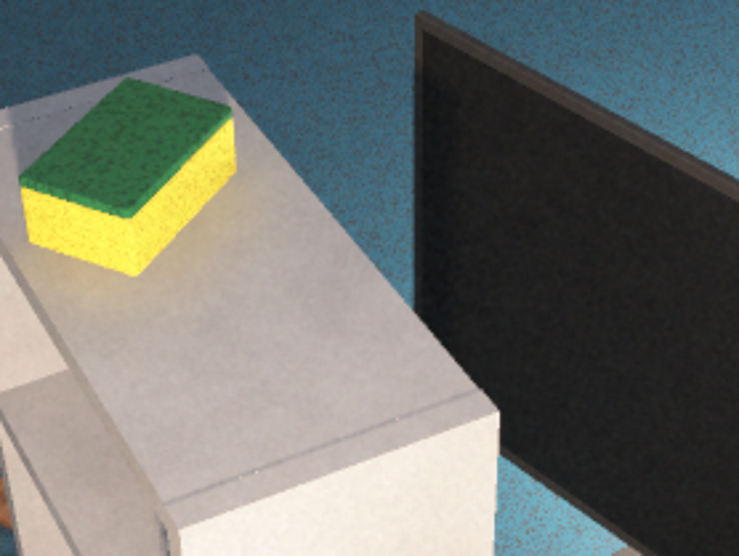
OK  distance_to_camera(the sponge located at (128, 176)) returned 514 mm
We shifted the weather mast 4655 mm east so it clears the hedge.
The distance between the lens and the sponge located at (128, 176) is 514 mm.
